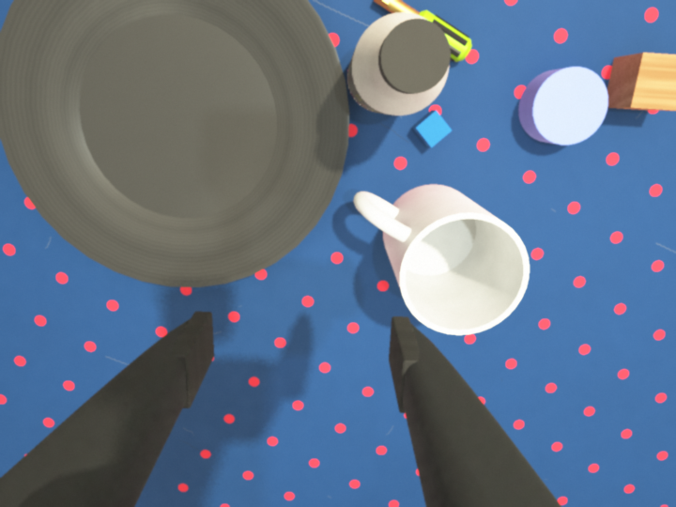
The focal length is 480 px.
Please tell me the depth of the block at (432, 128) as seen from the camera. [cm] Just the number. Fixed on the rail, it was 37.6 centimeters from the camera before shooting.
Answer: 37.6
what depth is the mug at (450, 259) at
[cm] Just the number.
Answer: 42.5
